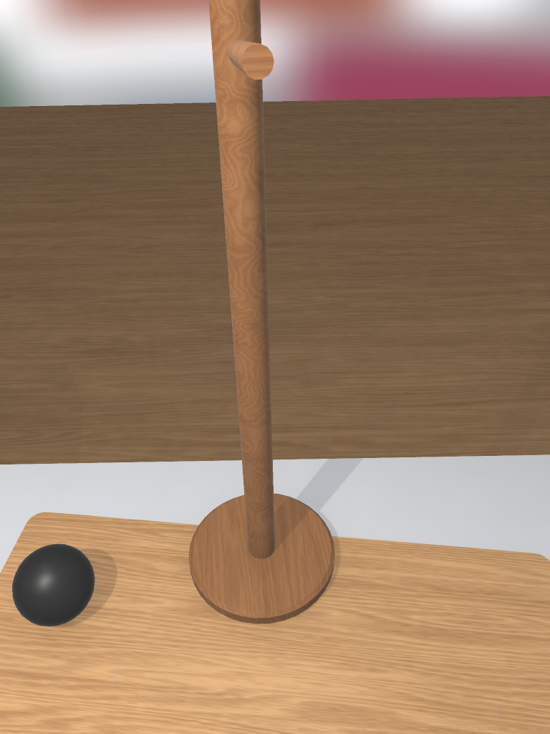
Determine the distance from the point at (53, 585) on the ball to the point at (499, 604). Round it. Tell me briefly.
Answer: My estimate is 32 cm.
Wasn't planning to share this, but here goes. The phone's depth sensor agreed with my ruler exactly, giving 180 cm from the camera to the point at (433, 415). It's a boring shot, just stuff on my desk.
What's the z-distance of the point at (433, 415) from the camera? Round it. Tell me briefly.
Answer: No need to estimate: it's 180 cm.
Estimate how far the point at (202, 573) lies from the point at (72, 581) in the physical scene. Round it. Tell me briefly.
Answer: Straight line: 10 cm.
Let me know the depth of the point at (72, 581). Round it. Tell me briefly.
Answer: The depth is 43 cm.
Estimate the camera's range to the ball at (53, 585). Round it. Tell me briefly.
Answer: Depth: 42 cm.
